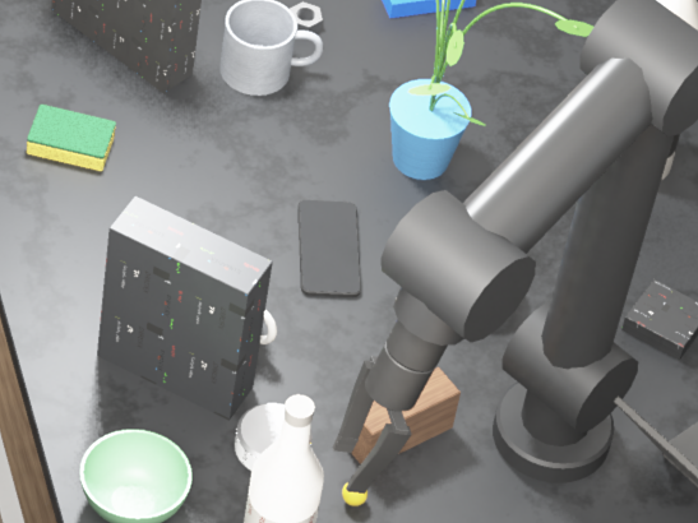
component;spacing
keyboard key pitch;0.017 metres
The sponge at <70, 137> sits 4.05 metres from the camera.
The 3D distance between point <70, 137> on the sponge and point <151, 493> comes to 0.52 metres.
